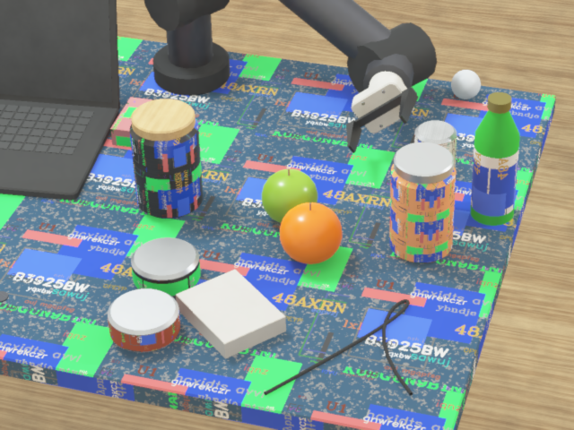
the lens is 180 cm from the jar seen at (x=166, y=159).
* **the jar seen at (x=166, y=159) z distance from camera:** 180 cm
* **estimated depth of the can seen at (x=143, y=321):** 166 cm
